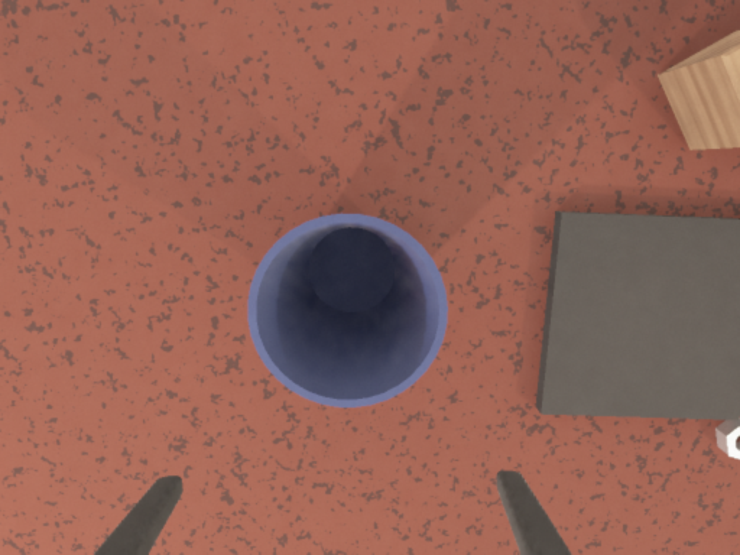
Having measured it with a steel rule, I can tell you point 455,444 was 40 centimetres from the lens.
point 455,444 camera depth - 40 centimetres
